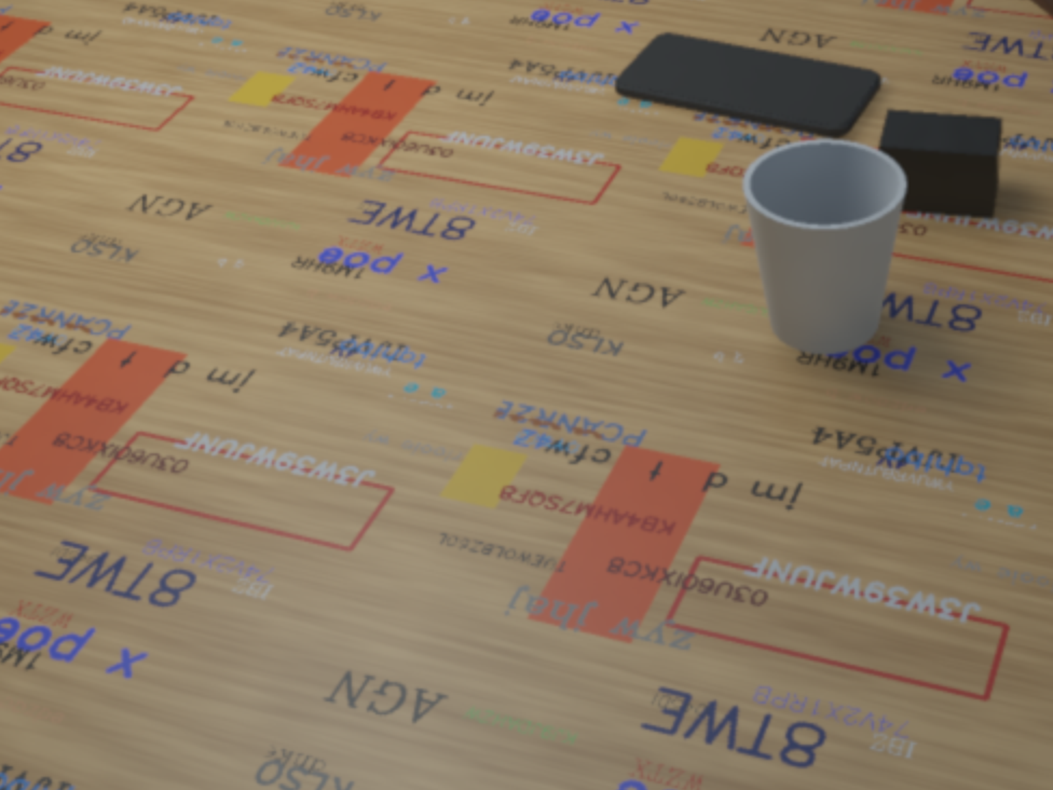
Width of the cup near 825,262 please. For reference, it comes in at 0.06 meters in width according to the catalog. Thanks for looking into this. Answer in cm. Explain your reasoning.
Real size = 6.0 cm (as stated)
Answer: 6.0 cm
